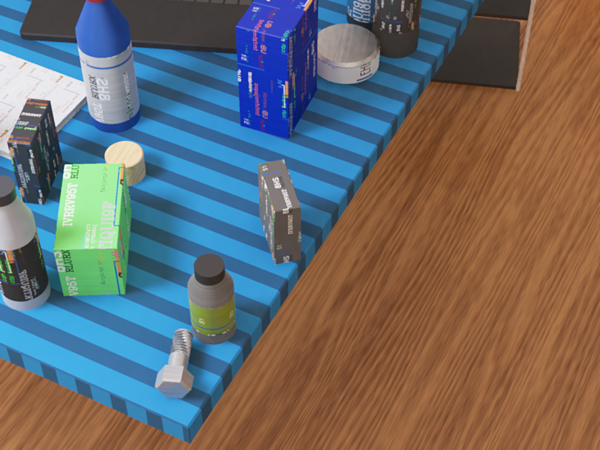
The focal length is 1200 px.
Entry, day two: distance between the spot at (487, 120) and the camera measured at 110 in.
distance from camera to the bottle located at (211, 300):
46.9 in
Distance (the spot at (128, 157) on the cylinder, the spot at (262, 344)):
40.6 in
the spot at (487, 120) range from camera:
110 in
